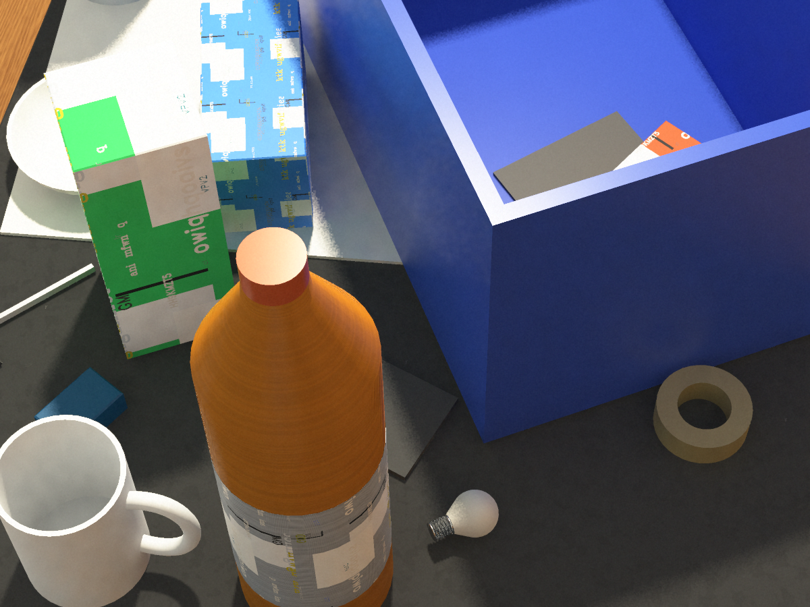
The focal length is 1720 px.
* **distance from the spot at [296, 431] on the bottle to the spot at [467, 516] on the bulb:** 234 mm
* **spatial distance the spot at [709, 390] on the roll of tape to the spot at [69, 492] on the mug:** 384 mm
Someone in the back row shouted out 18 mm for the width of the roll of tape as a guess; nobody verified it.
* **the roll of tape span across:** 56 mm
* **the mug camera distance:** 1000 mm
